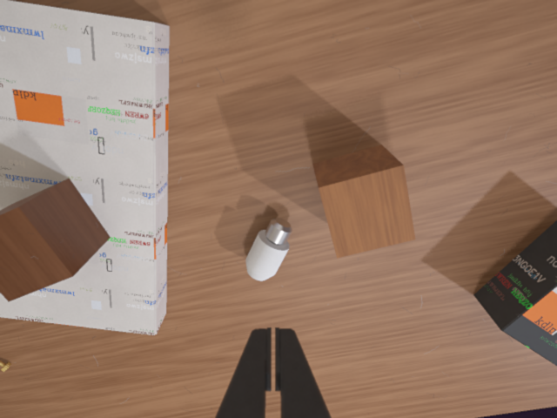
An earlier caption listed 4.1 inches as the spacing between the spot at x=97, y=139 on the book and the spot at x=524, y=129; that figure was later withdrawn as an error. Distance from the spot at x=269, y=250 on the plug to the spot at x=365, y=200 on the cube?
2.8 inches
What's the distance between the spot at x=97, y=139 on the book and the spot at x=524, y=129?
9.7 inches
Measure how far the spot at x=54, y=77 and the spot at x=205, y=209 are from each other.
4.3 inches
